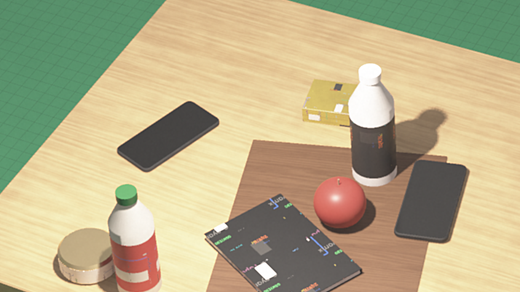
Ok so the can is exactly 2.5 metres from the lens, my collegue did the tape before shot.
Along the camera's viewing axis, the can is 2.5 metres out.
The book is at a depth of 2.49 metres.
